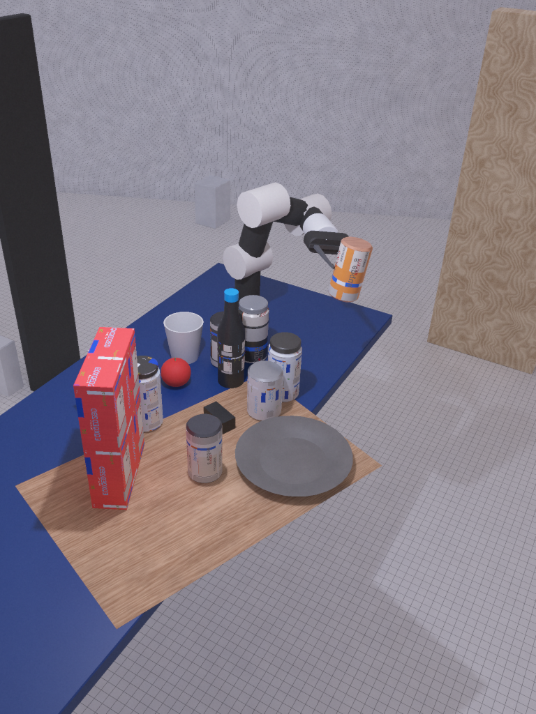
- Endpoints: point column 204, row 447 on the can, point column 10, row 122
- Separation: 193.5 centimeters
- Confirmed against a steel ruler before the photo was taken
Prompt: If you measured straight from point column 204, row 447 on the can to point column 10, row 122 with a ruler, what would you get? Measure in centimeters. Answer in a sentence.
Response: The straight-line distance between point column 204, row 447 on the can and point column 10, row 122 is 193.5 centimeters.

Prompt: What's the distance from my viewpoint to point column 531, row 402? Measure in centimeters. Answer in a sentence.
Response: Relative to the camera, point column 531, row 402 sits at a depth of 352.7 centimeters.

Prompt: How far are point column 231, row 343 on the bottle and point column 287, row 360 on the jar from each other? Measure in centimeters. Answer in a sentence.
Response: A straight line from point column 231, row 343 on the bottle to point column 287, row 360 on the jar would be 15.8 centimeters long.

